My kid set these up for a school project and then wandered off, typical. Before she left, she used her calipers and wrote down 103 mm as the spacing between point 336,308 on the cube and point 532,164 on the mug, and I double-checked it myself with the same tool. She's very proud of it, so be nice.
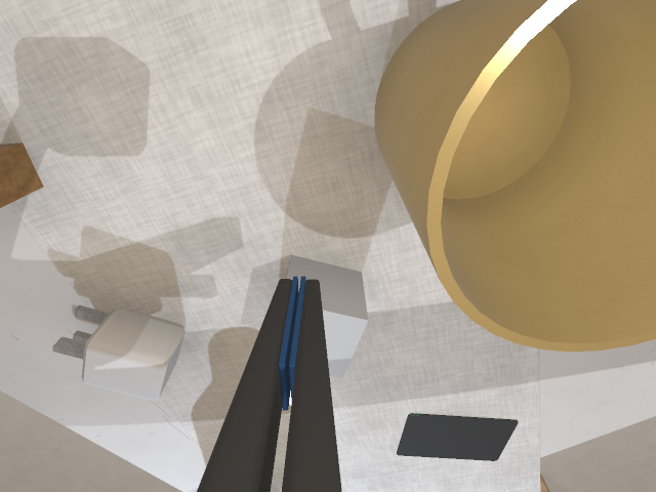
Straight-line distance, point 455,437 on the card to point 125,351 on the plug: 218 mm.
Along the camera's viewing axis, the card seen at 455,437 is 248 mm out.
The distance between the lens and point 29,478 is 1344 mm.
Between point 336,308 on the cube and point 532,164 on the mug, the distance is 103 mm.
